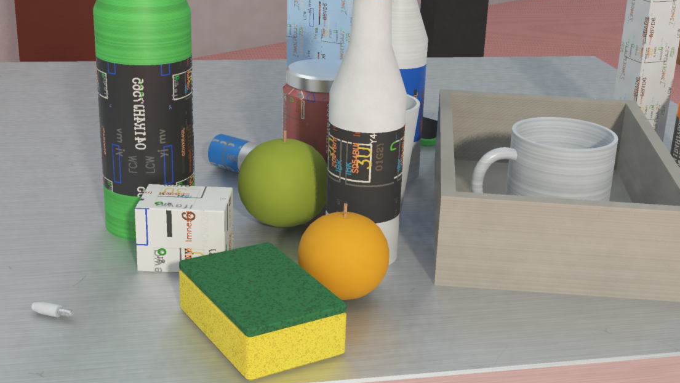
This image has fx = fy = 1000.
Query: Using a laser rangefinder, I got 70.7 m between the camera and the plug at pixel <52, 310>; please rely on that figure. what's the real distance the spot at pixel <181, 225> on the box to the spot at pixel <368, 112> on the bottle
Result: About 16.6 centimeters, straight-line.
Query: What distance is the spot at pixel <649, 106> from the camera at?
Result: It's roughly 103.2 centimeters from the lens.
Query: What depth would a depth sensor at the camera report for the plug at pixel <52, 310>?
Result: About 70.7 centimeters, going by the photo. Is 70.7 m a typo?
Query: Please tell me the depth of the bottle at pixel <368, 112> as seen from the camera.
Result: It's roughly 75 centimeters from the lens.
